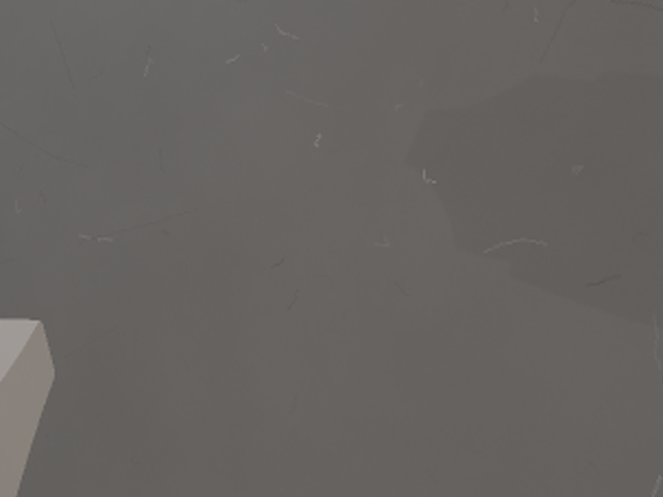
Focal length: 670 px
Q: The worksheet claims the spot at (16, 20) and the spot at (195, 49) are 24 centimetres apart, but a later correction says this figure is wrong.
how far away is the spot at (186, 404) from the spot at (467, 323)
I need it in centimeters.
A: 8.9 centimetres.
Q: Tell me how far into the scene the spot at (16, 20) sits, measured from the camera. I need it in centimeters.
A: 22.9 centimetres.
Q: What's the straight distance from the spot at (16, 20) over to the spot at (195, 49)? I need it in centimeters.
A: 7.6 centimetres.
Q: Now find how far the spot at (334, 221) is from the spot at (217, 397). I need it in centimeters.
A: 6.5 centimetres.
